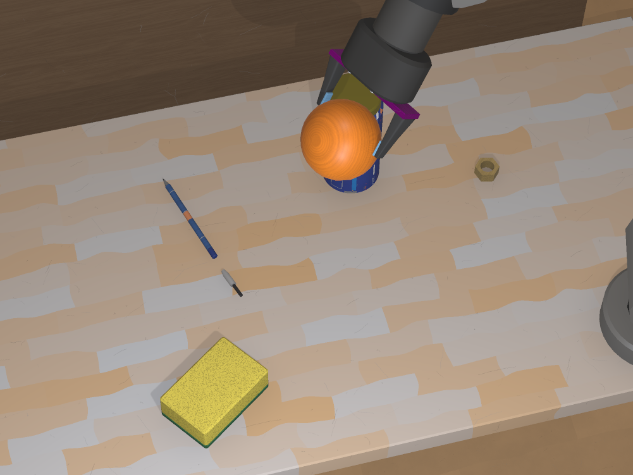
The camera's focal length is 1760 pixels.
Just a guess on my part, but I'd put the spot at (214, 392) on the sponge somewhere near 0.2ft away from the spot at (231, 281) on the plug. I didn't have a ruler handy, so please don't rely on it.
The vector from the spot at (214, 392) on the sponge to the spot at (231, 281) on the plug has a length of 0.5ft.
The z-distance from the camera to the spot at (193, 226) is 6.8ft.
